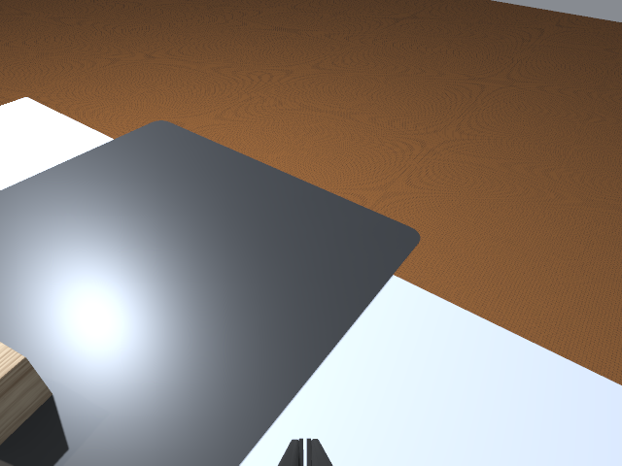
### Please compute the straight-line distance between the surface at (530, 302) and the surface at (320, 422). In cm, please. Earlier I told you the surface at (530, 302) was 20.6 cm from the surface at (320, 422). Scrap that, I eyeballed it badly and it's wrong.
~121.6 cm

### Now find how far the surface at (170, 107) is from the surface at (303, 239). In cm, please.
~204.3 cm

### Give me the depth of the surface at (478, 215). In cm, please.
~154.4 cm

